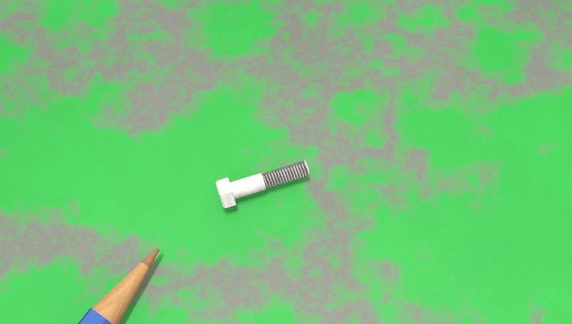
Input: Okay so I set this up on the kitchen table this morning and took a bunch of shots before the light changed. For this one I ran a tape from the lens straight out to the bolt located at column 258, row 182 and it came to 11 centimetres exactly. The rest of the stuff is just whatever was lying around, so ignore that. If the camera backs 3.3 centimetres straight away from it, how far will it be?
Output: 14.3 centimetres
